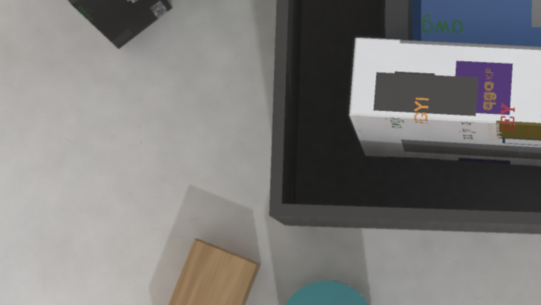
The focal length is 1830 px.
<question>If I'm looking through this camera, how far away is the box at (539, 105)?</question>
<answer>Roughly 793 mm.</answer>
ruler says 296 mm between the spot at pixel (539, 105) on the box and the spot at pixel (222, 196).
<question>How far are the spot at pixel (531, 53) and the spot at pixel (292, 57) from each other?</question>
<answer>Straight line: 158 mm.</answer>
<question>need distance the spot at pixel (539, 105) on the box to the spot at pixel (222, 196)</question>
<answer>Straight line: 296 mm.</answer>
